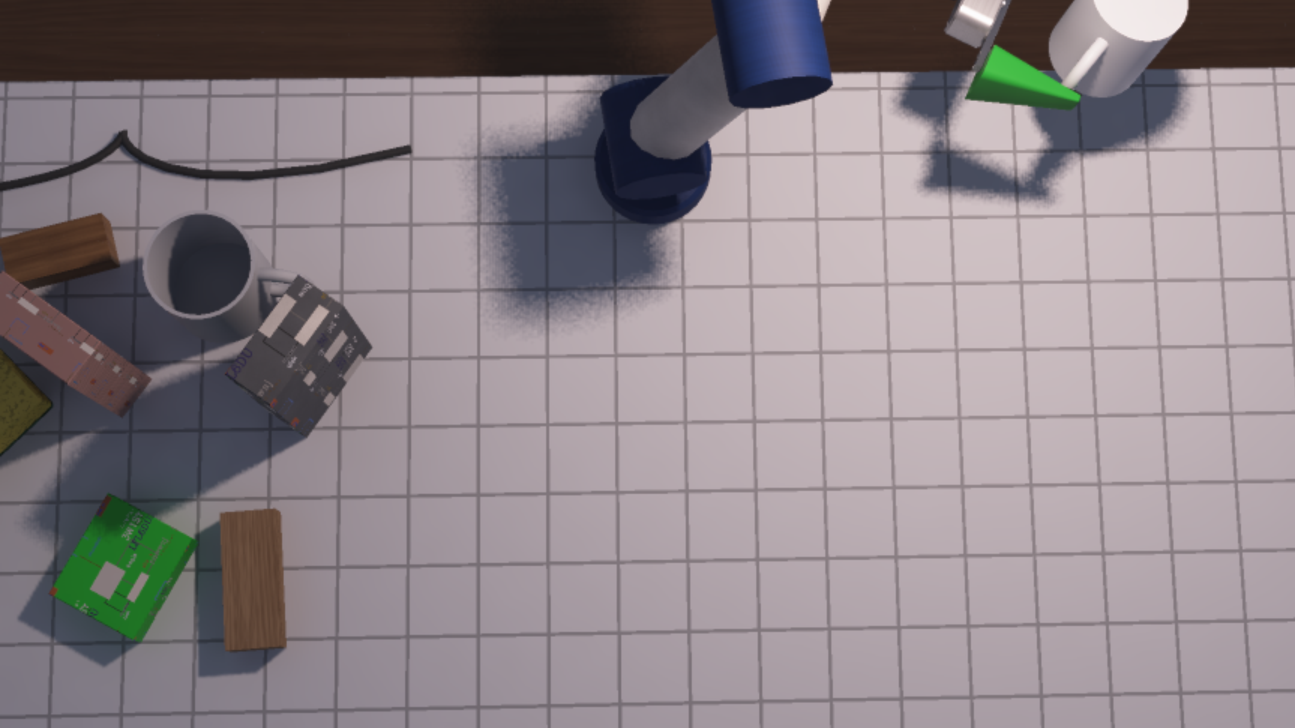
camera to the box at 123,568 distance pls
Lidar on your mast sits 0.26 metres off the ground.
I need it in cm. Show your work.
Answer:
Physical size ≈ 7.7 cm
Opposite edges: (79, 542), (168, 593)
Size in the image = √((168 - 79)² + (593 - 542)²) = 103 px
Focal length ≈ 2300 px
Depth = focal length · physical size / size in the image = 2300 · 7.7 / 103 = 171.9 cm
